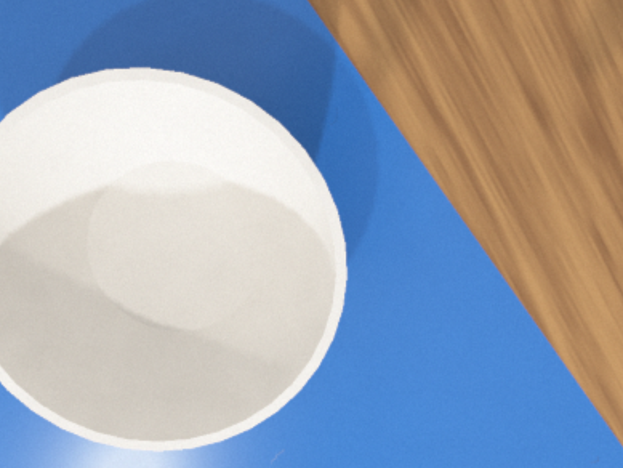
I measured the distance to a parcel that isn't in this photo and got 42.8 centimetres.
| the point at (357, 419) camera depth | 22.4 centimetres |
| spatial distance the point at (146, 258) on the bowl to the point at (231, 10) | 8.3 centimetres |
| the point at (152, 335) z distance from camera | 21.1 centimetres |
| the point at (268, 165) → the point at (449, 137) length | 6.2 centimetres |
